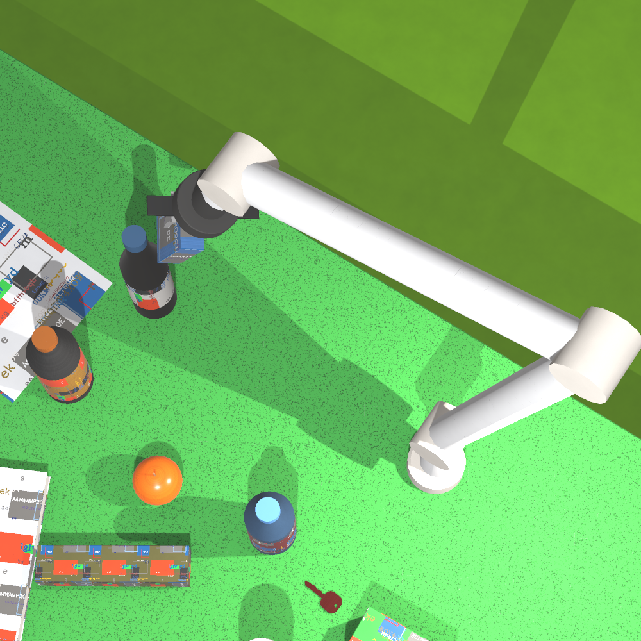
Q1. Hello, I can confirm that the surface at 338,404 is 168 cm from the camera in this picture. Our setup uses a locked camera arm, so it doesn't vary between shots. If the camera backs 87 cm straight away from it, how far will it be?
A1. Going by the figure you gave, it's 255 cm.

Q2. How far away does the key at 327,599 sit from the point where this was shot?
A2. Depth: 161 cm.

